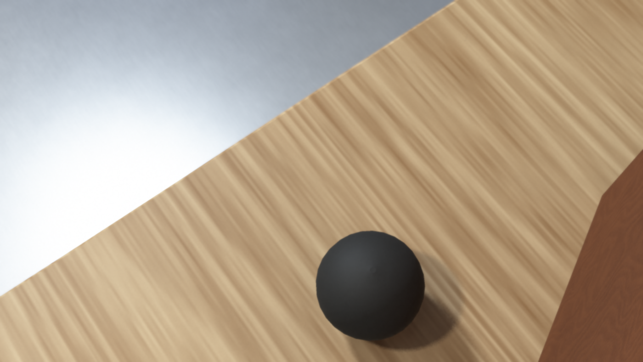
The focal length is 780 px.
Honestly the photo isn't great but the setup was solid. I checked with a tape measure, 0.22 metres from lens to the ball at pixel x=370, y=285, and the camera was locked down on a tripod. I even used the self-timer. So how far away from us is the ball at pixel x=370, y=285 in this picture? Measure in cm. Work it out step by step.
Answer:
Distance from the camera = 22.0 cm, as given
So the depth is 22.0 cm.
